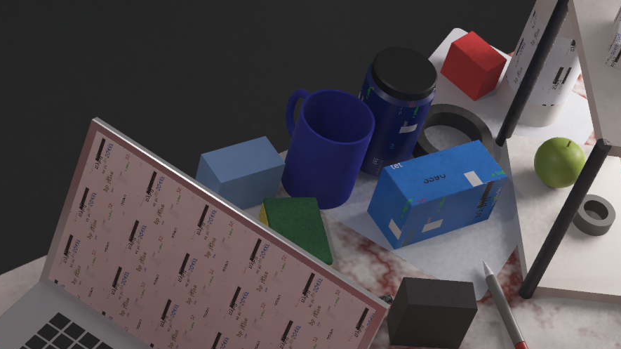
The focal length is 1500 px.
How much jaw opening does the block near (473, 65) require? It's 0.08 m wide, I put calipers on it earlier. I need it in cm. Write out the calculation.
Actual size = 8.0 cm (from the question)
Answer: 8.0 cm
